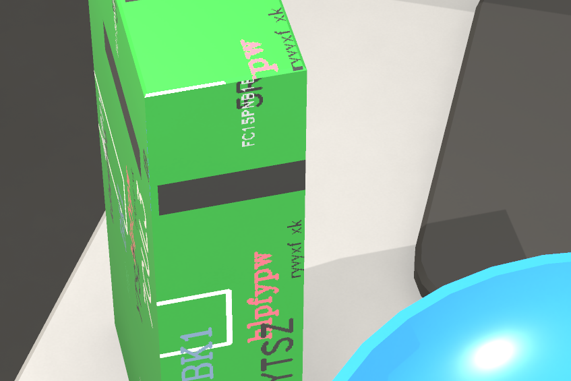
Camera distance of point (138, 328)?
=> 24.2 inches.
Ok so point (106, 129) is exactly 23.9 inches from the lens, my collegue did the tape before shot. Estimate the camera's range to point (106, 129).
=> 23.9 inches.
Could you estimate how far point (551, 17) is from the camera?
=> 30.7 inches.
